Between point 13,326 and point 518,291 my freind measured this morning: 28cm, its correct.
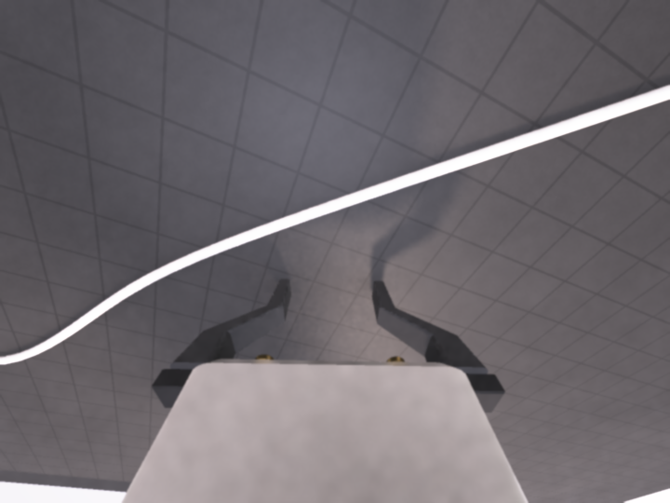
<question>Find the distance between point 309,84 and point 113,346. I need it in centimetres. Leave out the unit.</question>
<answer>18.2</answer>
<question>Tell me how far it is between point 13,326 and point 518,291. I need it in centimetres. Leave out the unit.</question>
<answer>28</answer>
